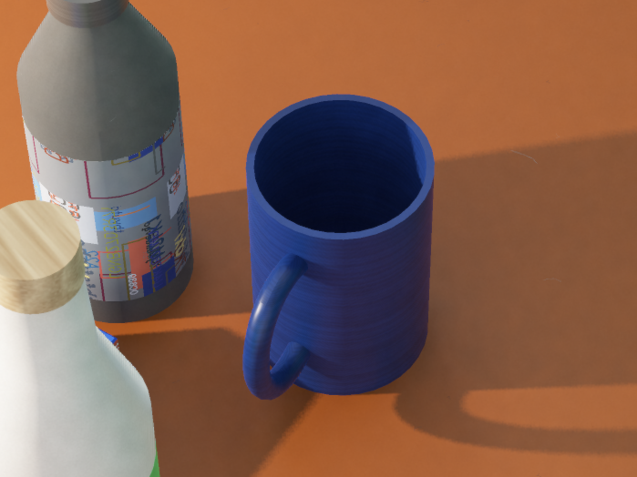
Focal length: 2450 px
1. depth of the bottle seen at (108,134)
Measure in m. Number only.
0.897
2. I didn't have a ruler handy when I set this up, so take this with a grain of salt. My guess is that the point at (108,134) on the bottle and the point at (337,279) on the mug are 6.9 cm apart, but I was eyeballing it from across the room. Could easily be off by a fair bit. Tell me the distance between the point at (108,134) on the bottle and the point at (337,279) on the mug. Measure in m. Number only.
0.1
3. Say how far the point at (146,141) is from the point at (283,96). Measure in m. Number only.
0.164
